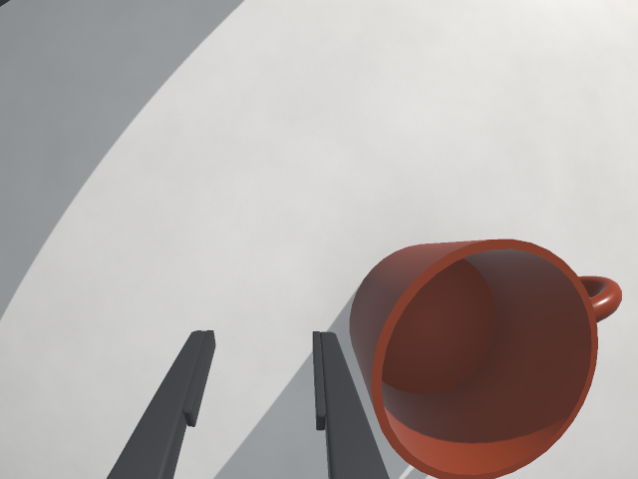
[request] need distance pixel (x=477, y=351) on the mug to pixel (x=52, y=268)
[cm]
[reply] 23.9 centimeters.
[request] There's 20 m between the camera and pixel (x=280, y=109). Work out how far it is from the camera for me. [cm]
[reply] About 19.9 centimeters, going by the photo. Is 20 m a typo?
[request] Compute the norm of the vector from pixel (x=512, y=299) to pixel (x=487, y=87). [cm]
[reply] 11.6 centimeters.
